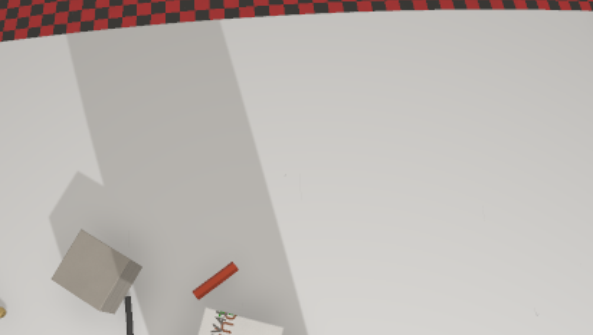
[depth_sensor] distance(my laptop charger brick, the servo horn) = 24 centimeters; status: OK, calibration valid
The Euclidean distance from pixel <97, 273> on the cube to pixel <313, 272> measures 18.3 centimeters.
